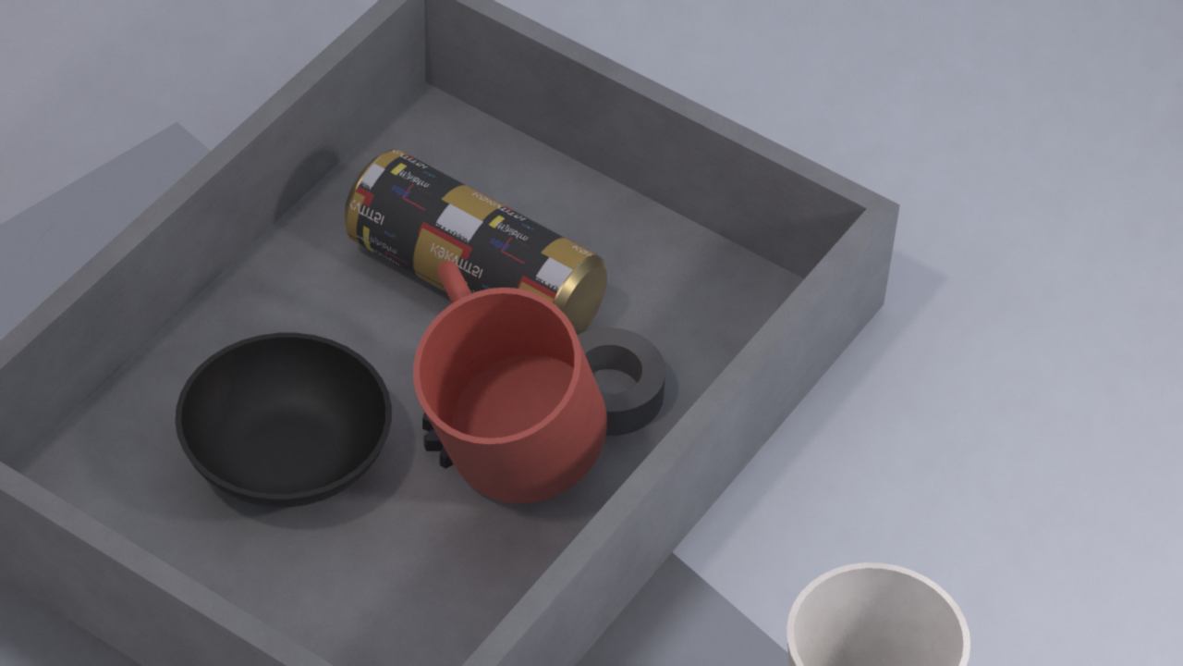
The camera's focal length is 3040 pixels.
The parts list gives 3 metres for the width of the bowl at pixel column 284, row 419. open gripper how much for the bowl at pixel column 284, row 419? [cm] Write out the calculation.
3 metres can't be right, so I'll go by the picture.
Distance from the camera ≈ 147.2 cm
Opposite edges: (175, 420), (391, 420)
Size in pixels = 391 - 175 = 216 px
Real size = distance from the camera * size in pixels / focal length = 147.2 * 216 / 3040 = 10.5 cm
